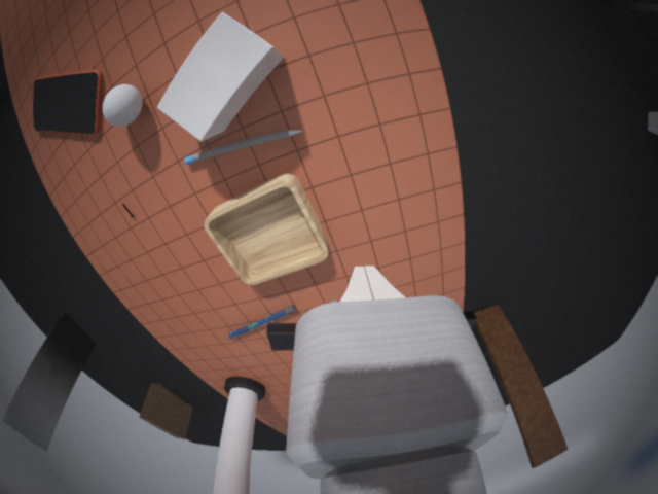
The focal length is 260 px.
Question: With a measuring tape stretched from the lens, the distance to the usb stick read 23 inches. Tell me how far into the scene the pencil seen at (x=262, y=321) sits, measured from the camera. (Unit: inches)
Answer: 13.7

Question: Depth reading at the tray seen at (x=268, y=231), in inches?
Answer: 10.8

